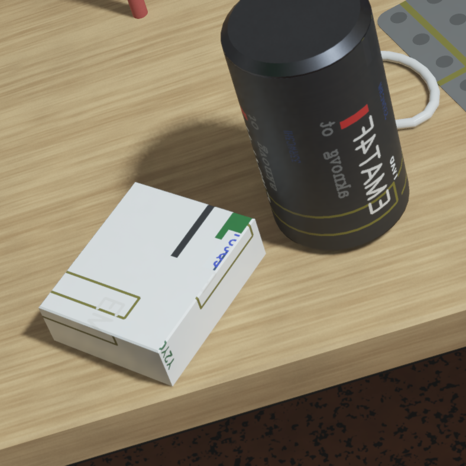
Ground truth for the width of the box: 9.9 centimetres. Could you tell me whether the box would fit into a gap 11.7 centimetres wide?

yes

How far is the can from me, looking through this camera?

94.6 centimetres.

